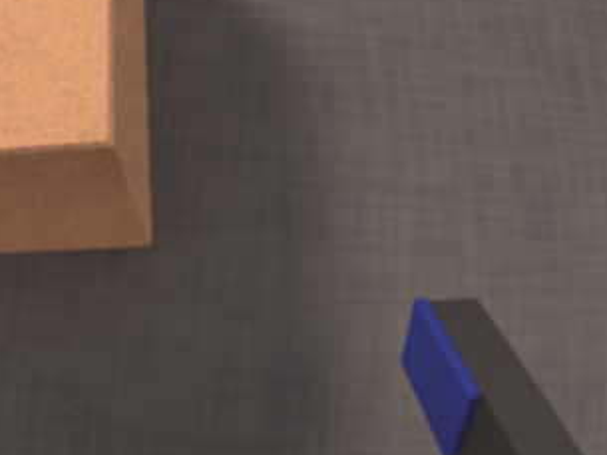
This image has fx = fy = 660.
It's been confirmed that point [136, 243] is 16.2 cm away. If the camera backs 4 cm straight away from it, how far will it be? 20.2 cm
